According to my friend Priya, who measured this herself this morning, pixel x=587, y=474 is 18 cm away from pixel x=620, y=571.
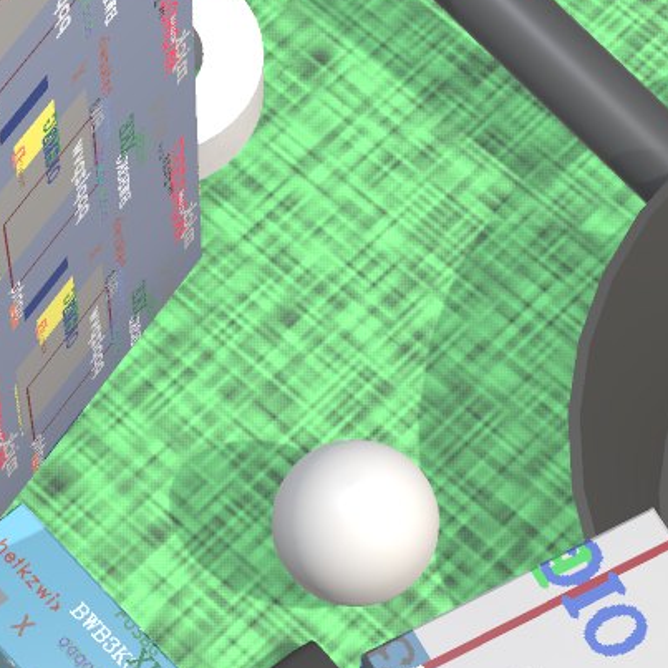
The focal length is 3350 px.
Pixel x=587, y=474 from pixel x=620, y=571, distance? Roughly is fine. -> I get 18 cm.
